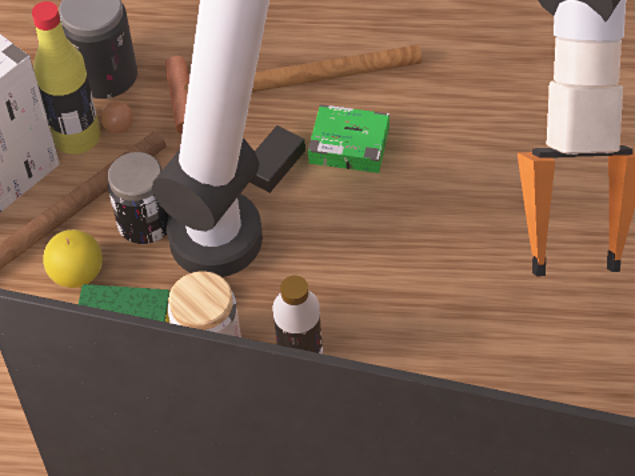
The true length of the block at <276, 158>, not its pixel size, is 0.08m.
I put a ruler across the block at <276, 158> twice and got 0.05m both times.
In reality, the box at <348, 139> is 0.09m wide.
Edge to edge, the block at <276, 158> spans 0.05m.
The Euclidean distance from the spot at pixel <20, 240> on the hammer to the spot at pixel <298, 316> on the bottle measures 0.39m.
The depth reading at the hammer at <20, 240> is 1.99m.
